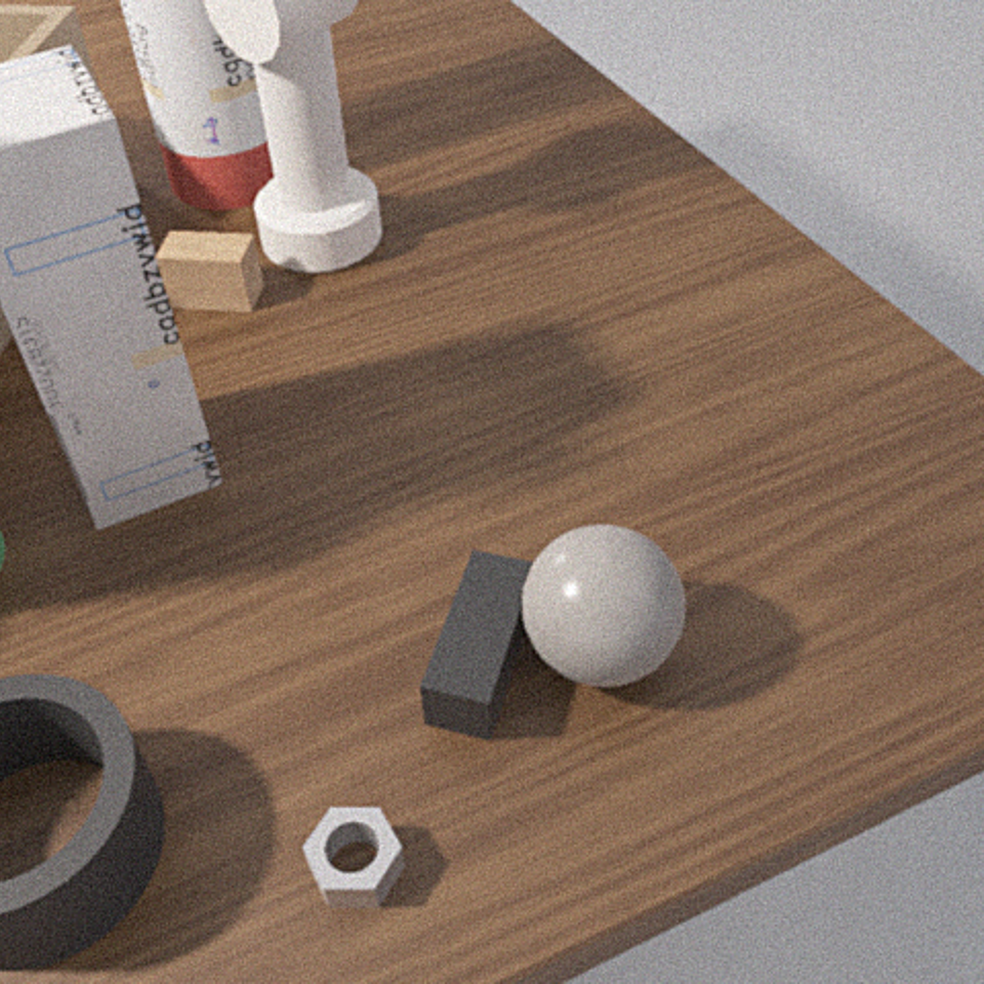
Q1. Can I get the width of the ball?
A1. 0.063 metres

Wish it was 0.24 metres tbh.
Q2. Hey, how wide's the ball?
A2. 0.063 metres

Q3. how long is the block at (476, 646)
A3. 0.079 metres

